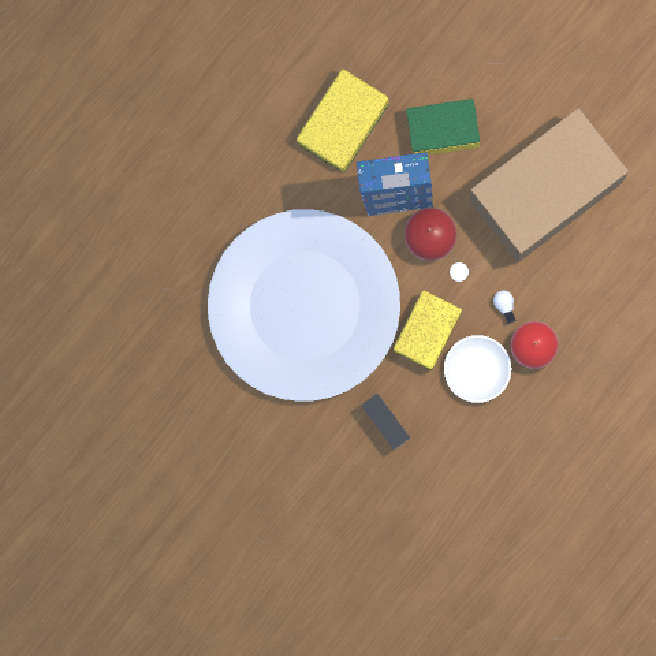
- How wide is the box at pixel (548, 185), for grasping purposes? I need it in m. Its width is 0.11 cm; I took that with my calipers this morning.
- About 0.11m, going by the photo. Is 0.11 cm a typo?
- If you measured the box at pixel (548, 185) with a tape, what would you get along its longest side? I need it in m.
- 0.18m
